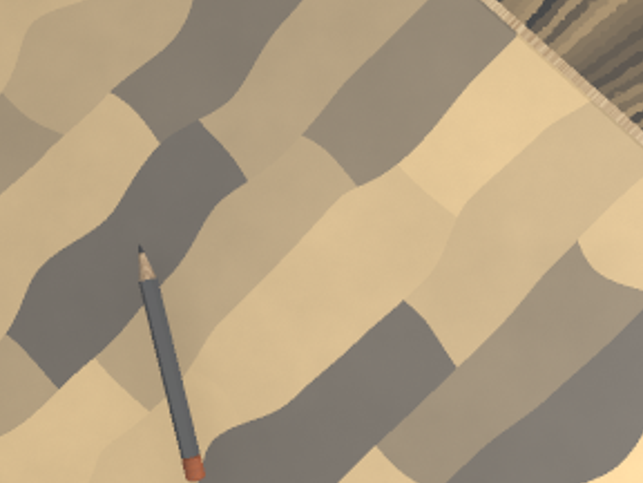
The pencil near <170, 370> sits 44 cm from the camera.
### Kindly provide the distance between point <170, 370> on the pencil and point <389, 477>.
12.6 cm.

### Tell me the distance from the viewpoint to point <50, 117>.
45.4 cm.

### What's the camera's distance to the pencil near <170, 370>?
44 cm.

